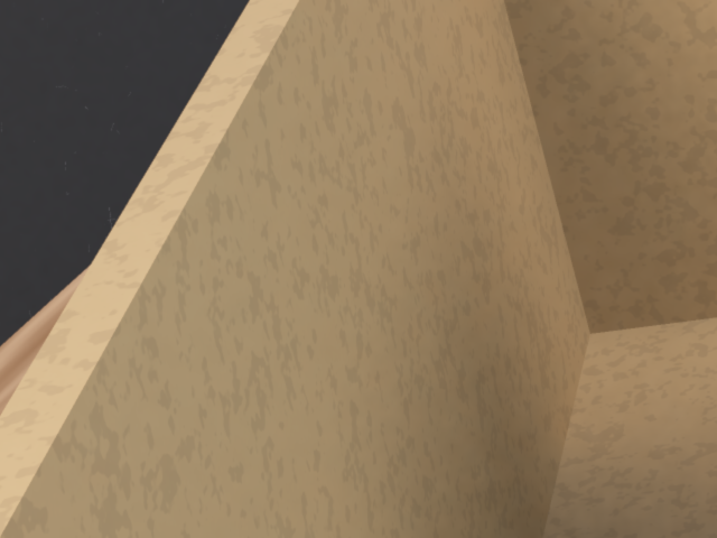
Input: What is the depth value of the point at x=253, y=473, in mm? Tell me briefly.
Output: Looks like 281 mm.
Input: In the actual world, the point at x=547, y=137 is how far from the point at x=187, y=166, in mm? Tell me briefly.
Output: About 171 mm apart.
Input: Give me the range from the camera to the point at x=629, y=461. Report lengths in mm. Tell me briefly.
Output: Roughly 419 mm from the viewpoint.
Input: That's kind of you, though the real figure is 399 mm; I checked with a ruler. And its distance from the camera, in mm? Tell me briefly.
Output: According to the information above, 399 mm.
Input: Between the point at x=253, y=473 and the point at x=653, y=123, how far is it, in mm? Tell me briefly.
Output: I get 168 mm.
